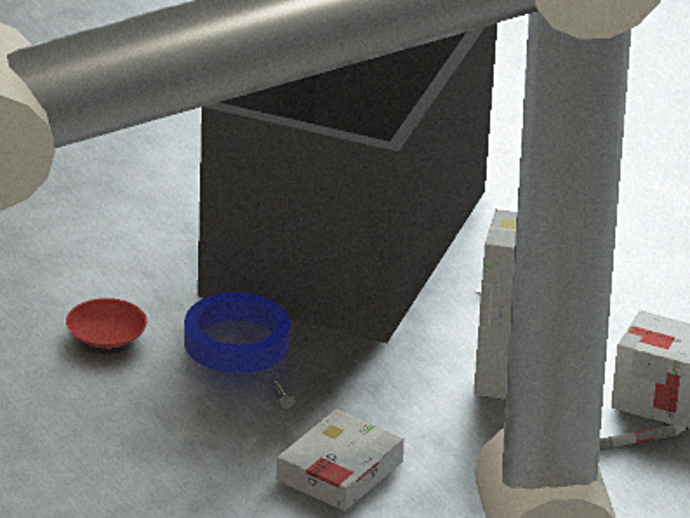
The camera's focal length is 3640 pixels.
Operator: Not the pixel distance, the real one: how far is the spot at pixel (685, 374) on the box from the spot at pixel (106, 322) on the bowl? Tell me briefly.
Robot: It's about 0.57 metres.
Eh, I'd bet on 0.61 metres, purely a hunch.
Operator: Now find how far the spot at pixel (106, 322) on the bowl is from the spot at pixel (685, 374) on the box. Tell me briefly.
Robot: Roughly 0.57 metres.
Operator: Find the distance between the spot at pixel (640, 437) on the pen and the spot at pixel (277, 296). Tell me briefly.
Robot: About 0.39 metres, straight-line.
